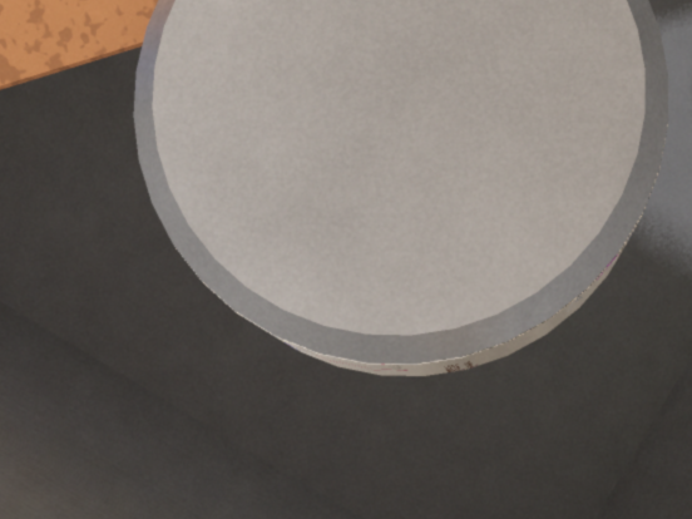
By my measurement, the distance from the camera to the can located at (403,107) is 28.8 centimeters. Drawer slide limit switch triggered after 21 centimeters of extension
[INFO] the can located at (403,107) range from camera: 28.8 centimeters
